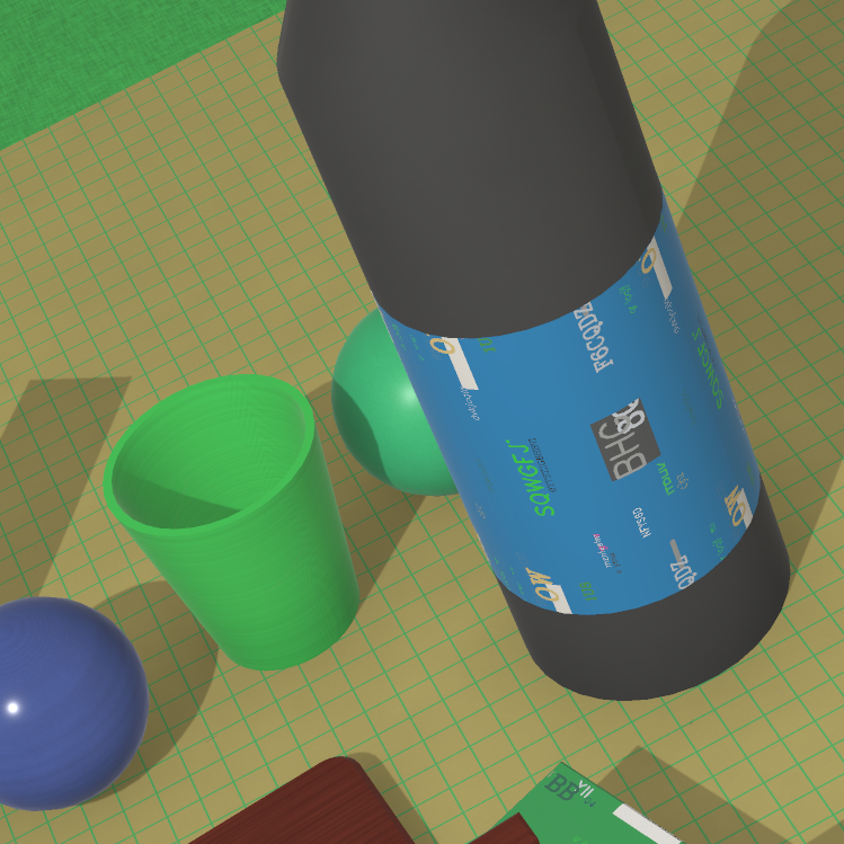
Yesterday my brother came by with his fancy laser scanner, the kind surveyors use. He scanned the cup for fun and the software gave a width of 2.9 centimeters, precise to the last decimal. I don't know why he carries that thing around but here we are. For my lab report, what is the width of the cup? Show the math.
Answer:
Real span ~ 2.9 cm (from the question)
There's nothing to calculate: the width is 2.9 cm.
